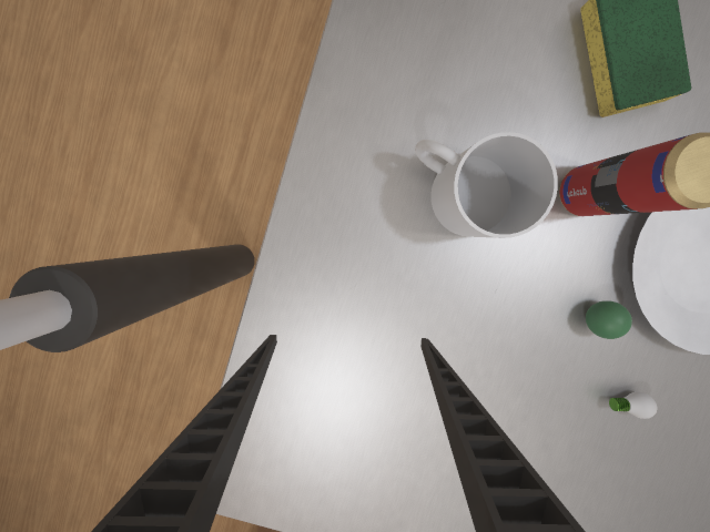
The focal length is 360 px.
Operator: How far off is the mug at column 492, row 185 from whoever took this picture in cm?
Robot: 38 centimeters
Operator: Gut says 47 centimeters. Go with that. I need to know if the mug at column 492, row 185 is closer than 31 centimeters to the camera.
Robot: nope
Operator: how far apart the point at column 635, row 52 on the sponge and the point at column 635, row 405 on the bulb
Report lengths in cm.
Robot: 36 centimeters
